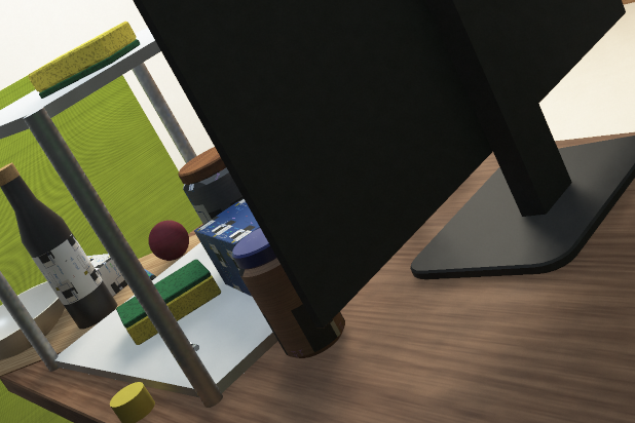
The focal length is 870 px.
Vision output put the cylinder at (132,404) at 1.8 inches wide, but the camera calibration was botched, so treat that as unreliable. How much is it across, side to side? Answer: About 1.4 inches
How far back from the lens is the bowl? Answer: About 50.7 inches
